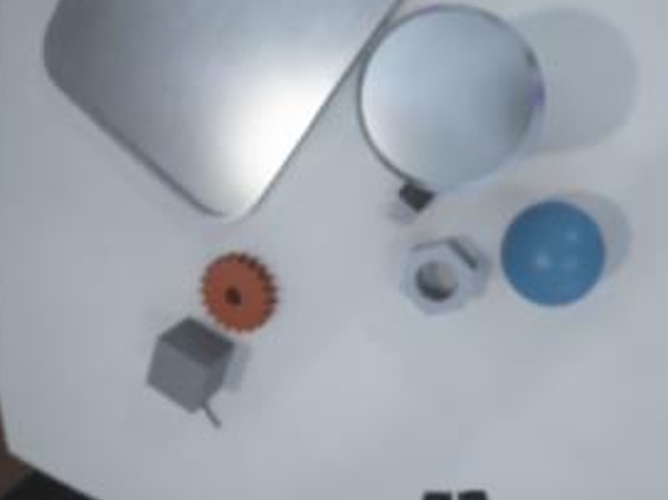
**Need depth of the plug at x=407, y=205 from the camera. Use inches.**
12.8 inches

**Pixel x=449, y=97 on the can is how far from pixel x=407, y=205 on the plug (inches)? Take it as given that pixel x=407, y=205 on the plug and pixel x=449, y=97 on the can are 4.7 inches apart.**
4.7 inches

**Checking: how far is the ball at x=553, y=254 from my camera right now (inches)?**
10.2 inches

